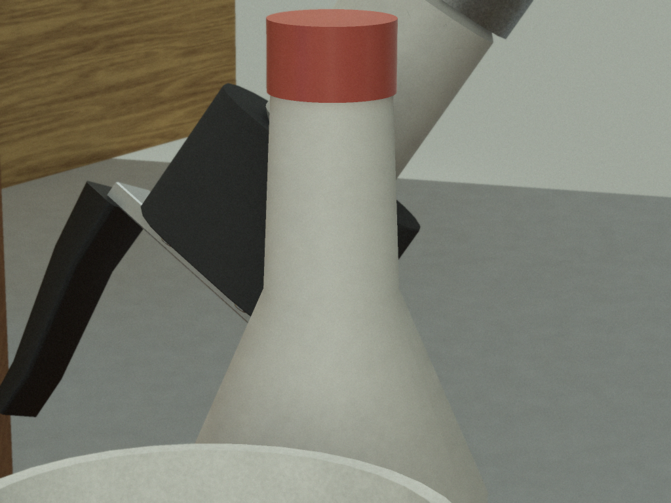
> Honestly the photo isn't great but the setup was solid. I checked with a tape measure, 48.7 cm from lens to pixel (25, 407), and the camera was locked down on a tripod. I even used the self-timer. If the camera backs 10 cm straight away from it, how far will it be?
It works out to 58.7 cm.
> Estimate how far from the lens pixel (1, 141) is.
Measured from the camera, pixel (1, 141) is 356.7 cm away.
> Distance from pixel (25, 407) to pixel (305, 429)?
The direct distance between pixel (305, 429) and pixel (25, 407) works out to 16.9 cm.
